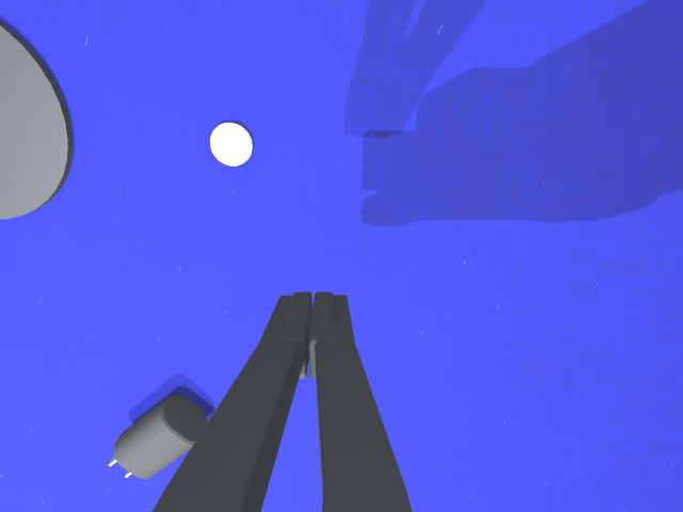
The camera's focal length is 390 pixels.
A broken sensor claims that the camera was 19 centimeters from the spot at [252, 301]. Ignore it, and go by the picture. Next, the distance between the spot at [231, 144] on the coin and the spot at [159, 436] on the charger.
16.7 centimeters.
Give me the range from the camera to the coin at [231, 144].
18.3 centimeters.
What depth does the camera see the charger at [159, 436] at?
22 centimeters.
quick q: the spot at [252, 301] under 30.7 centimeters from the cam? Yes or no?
Yes.
